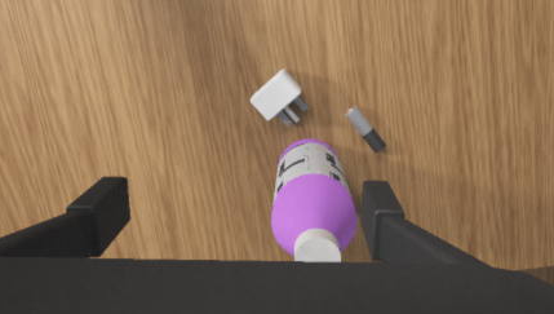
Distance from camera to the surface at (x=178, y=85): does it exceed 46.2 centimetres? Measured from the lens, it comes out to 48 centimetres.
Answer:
yep
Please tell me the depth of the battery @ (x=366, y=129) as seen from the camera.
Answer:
46.9 centimetres
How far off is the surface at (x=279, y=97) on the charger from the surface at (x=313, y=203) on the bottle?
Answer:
14 centimetres
